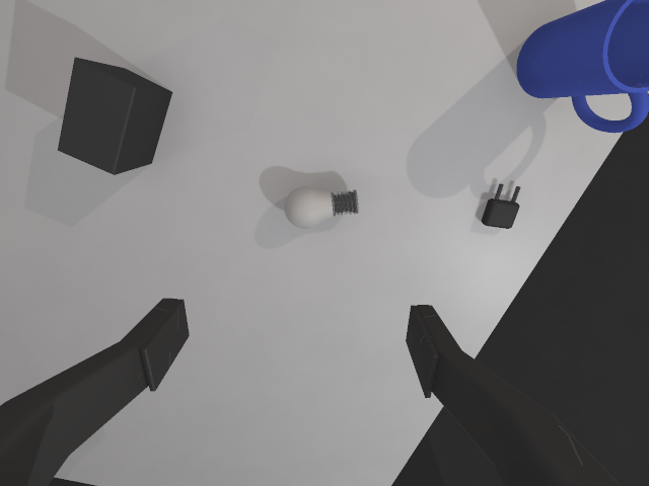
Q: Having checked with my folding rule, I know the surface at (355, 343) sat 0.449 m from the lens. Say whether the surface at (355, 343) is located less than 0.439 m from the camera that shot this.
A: No
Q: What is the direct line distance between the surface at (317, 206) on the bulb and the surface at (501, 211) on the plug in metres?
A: 0.207 m
